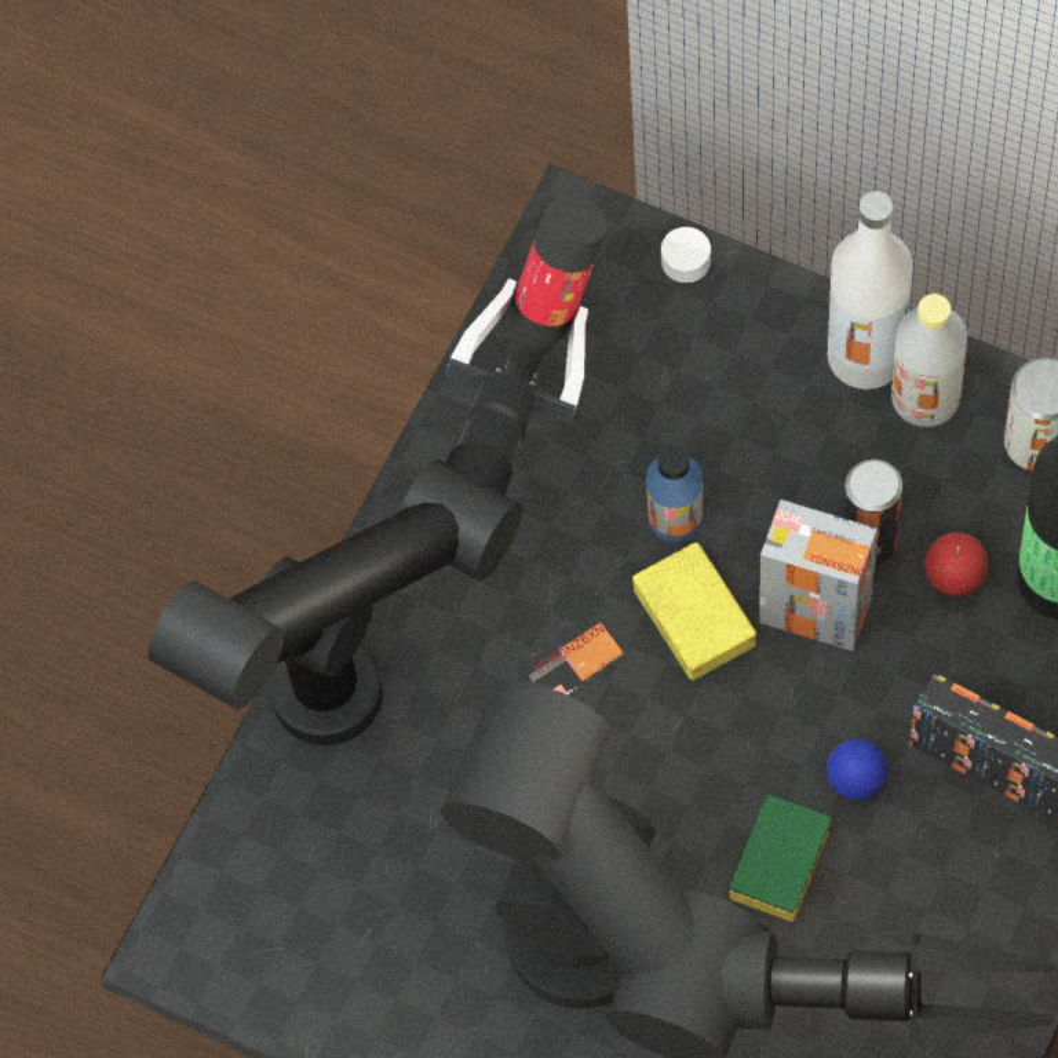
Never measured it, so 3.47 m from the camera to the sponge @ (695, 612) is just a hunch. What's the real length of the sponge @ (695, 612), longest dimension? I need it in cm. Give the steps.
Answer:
Distance from the camera ≈ 383.0 cm
Opposite edges: (662, 561), (727, 663)
Apparent span = sqrt((727 - 662)^2 + (663 - 561)^2) = 121 px
Focal length ≈ 4070 px
Actual span = distance from the camera * apparent span / focal length = 383.0 * 121 / 4070 = 11.4 cm
